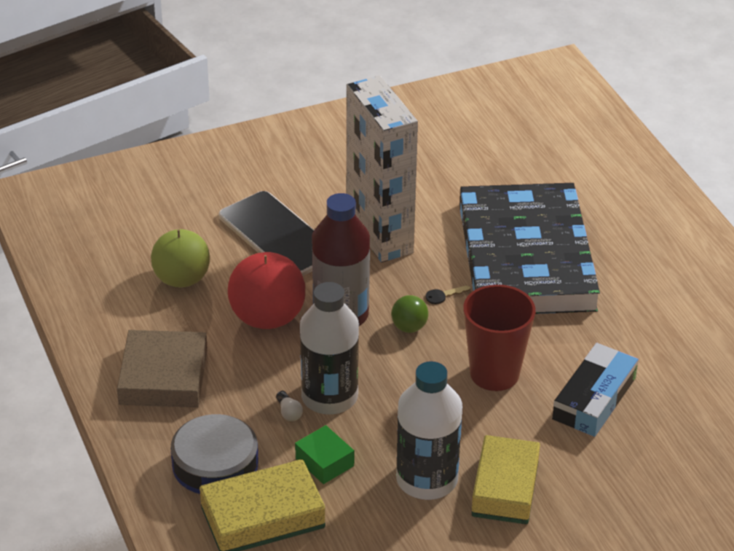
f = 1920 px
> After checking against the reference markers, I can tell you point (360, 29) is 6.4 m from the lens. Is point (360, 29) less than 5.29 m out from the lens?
no
